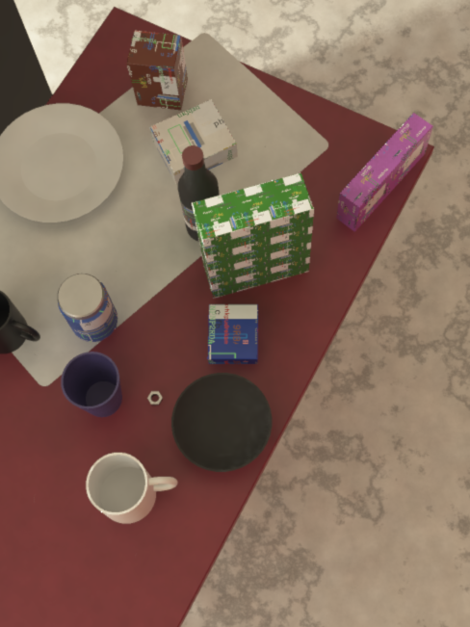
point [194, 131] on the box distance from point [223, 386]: 0.42 m
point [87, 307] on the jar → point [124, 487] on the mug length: 0.27 m
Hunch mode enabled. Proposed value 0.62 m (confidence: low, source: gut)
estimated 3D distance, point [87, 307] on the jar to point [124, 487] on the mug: 0.27 m
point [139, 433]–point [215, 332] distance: 0.19 m
